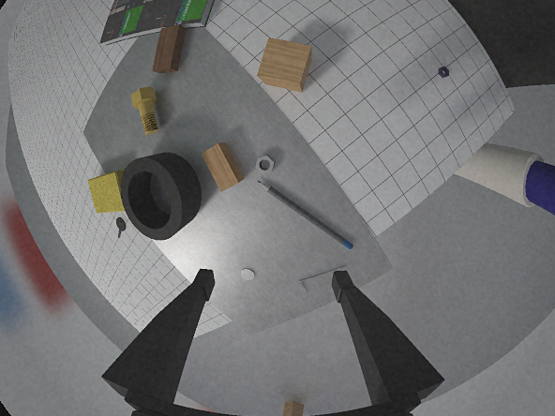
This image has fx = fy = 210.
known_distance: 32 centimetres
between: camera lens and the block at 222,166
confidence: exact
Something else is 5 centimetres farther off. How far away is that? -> 37 centimetres.
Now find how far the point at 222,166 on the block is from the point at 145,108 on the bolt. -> 18.6 centimetres.
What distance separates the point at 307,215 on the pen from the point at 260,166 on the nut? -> 10.9 centimetres.
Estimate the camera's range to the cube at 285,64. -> 23 centimetres.
